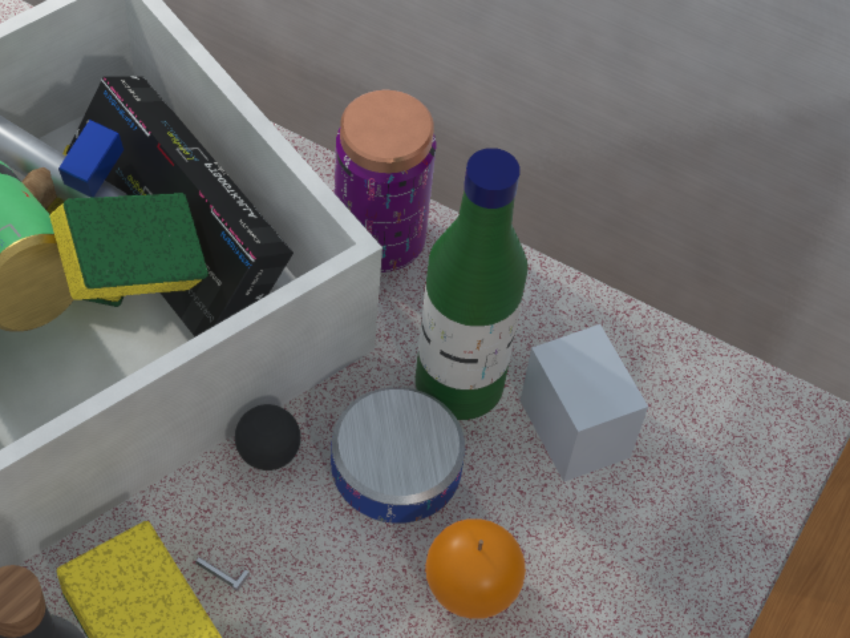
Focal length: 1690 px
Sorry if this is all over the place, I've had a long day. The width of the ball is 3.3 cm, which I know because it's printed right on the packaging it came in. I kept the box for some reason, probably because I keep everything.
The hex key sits 85.9 cm from the camera.
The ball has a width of 3.3 cm.
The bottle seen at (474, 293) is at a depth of 81.4 cm.
